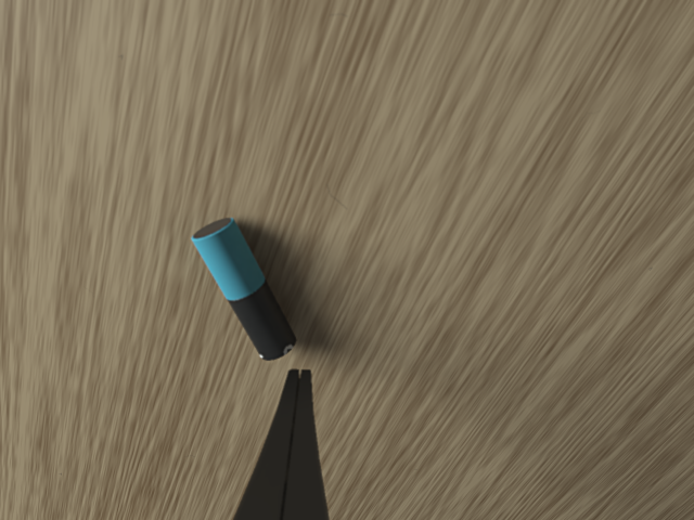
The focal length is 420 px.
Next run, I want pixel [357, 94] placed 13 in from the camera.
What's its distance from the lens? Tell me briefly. 4.7 in.
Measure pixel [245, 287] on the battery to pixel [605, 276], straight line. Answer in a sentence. That's roughly 5 in.
